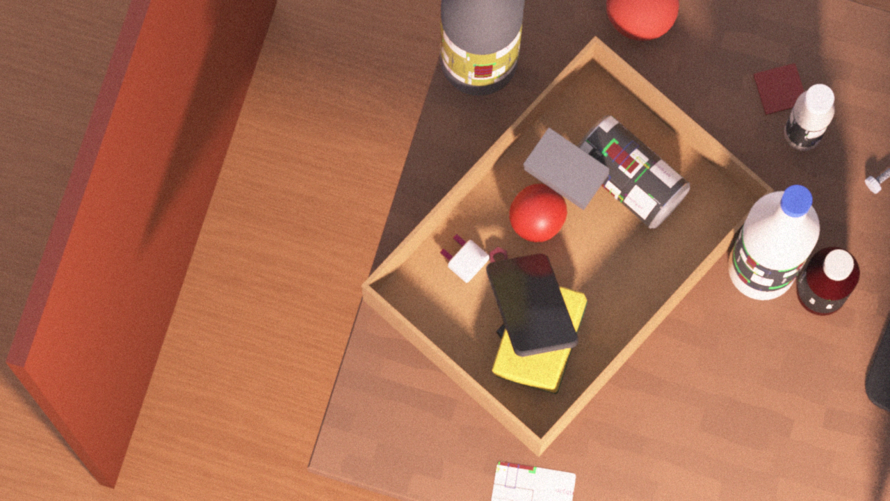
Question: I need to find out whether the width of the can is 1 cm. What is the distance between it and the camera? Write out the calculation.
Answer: Real size: about 6.5 cm
Edge pixels: (611, 193), (649, 149)
Size in the image = sqrt((649 - 611)^2 + (193 - 149)^2) = 58 px
Focal length: about 2820 px
Depth = focal length * real size / size in the image = 2820 * 6.5 / 58 = 316.0 cm
